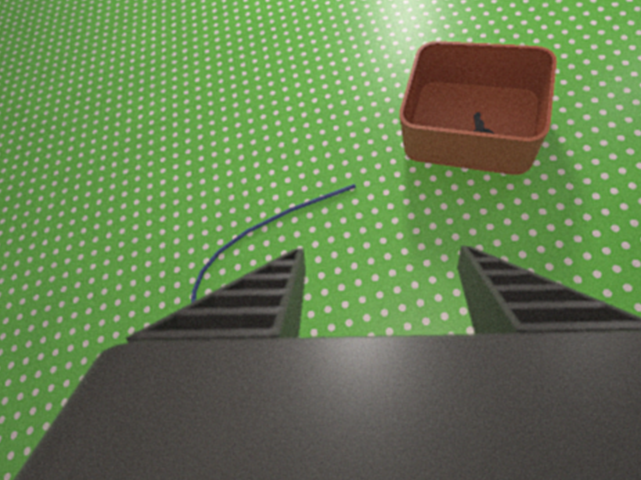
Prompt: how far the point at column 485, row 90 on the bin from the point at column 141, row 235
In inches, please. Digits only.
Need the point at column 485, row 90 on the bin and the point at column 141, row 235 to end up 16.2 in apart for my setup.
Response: 14.7

